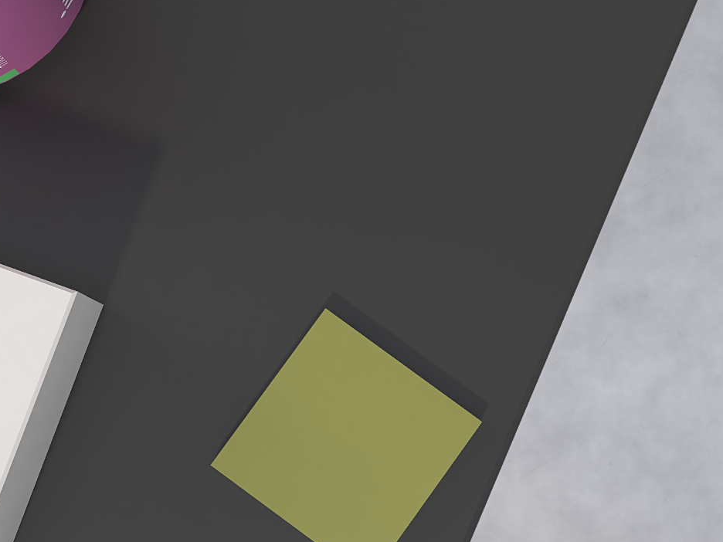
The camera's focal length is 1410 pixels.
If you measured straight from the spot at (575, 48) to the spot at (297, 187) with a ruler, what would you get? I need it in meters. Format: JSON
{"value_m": 0.078}

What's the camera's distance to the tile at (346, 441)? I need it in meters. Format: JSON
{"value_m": 0.34}

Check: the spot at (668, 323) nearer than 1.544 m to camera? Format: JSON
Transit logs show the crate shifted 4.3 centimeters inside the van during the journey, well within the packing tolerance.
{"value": true}

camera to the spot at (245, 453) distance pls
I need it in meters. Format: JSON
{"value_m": 0.339}

